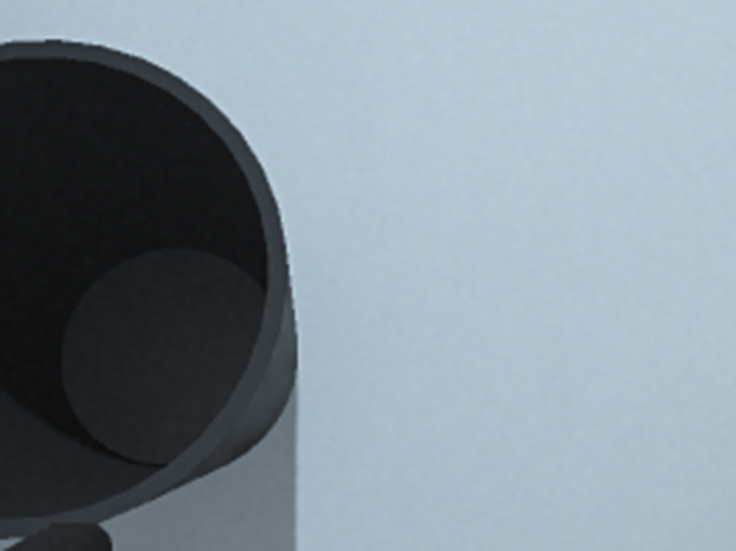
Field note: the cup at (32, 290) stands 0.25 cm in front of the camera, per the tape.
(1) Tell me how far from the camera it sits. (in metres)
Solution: It looks closer to 0.251 m, so I'd double-check that 0.25 cm.
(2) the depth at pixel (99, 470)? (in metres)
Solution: About 0.236 m
